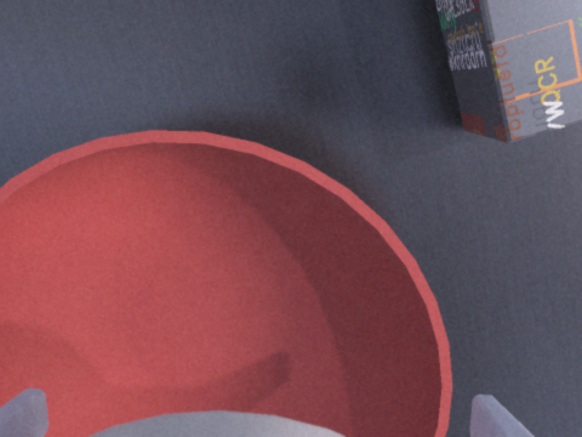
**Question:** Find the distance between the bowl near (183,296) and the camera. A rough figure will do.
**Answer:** 19 centimeters

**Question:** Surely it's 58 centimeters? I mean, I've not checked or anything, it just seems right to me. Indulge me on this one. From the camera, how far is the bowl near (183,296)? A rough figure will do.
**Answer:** 19 centimeters

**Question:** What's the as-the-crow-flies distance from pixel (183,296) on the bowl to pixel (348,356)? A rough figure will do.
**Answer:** 6 centimeters

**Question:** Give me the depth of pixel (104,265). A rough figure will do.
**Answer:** 19 centimeters

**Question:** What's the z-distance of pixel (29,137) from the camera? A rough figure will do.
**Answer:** 18 centimeters

